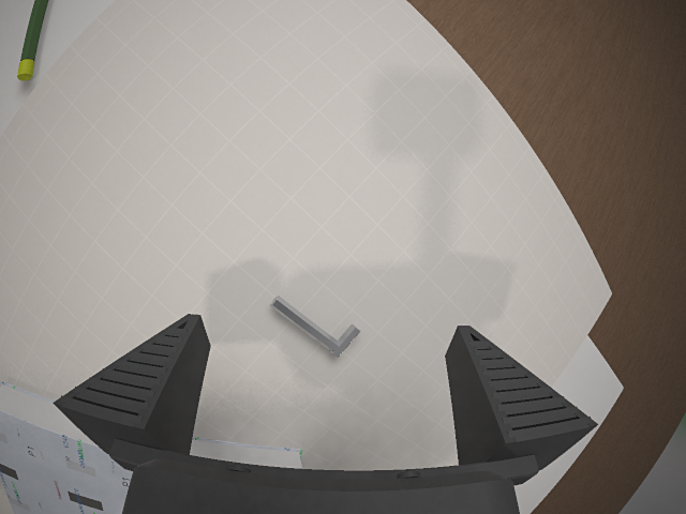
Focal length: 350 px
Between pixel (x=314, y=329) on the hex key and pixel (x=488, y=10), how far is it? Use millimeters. 1492mm
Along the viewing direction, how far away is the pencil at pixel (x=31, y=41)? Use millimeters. 99mm
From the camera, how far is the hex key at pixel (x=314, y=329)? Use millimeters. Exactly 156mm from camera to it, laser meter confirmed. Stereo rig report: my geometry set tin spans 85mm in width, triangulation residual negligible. 156mm
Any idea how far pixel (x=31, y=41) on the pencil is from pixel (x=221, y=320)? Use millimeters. 175mm
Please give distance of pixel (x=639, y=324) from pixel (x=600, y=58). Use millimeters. 1559mm
